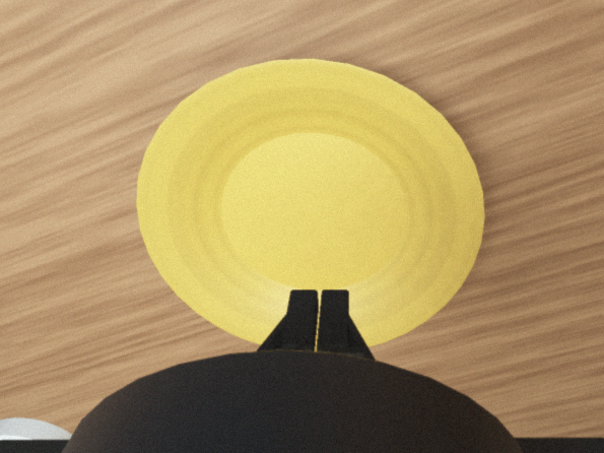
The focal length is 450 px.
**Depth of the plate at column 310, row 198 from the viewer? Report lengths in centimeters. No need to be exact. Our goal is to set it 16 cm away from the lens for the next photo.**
The plate at column 310, row 198 is at a depth of 28 cm.

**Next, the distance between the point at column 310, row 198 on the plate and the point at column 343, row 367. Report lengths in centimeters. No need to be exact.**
The vector from the point at column 310, row 198 on the plate to the point at column 343, row 367 has a length of 22 cm.

